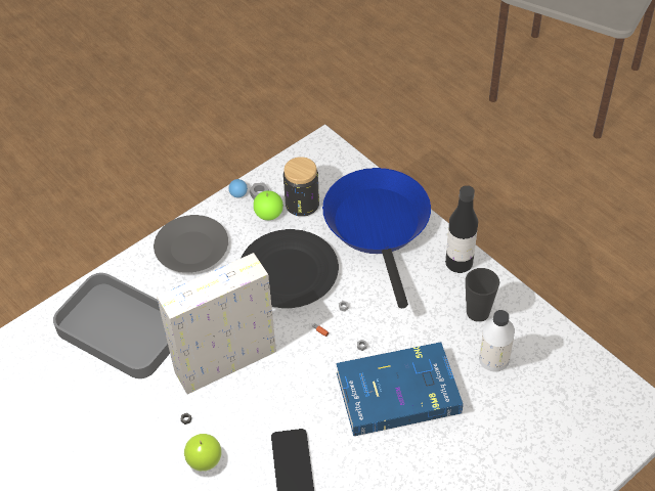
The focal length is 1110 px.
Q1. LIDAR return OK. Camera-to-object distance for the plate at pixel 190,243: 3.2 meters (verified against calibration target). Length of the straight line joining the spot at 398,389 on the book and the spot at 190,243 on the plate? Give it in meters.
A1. 0.78 meters.

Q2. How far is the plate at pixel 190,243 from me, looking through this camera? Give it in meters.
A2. 3.2 meters.

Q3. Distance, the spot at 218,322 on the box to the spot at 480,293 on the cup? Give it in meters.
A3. 0.74 meters.

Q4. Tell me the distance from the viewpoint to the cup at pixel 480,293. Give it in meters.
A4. 3.02 meters.

